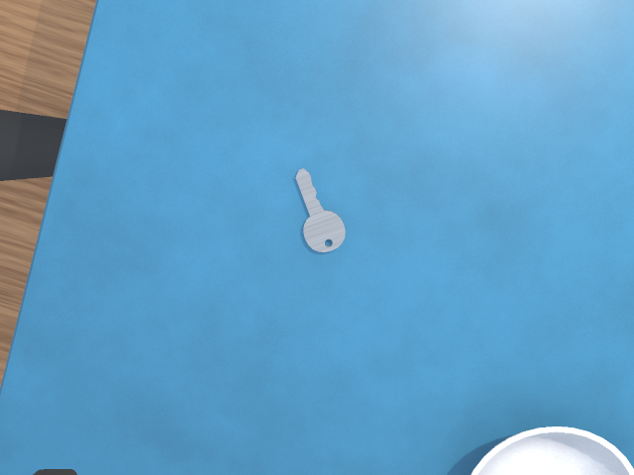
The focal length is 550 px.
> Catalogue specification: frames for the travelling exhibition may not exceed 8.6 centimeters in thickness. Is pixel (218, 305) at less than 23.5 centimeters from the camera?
no
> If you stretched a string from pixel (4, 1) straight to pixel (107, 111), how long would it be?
78 centimeters
